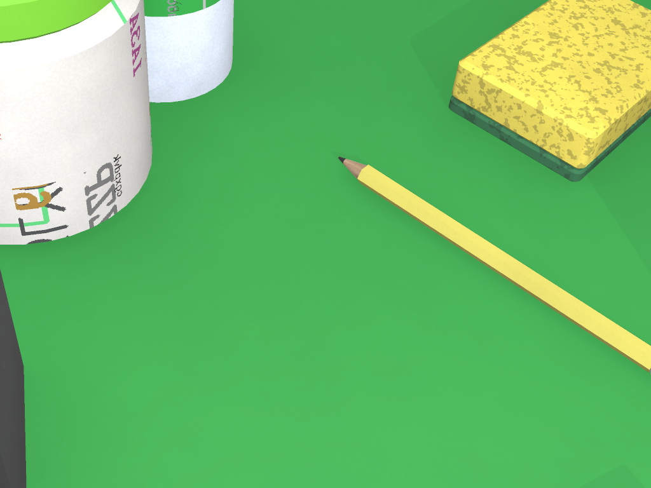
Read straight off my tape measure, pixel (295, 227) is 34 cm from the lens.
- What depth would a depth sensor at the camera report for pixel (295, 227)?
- 34 cm
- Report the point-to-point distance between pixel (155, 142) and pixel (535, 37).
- 16.4 cm
